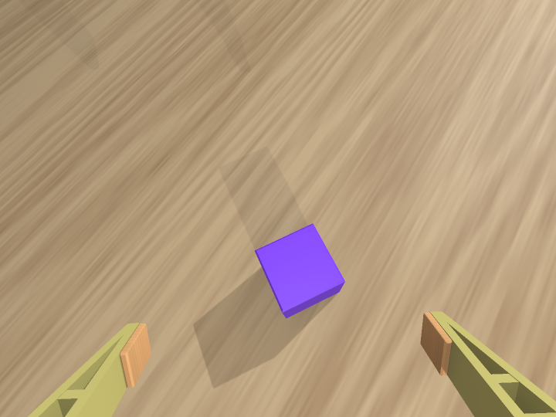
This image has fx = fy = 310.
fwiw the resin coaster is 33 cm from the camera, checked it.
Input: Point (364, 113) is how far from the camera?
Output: 27.5 cm
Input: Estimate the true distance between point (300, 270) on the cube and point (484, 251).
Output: 13.6 cm
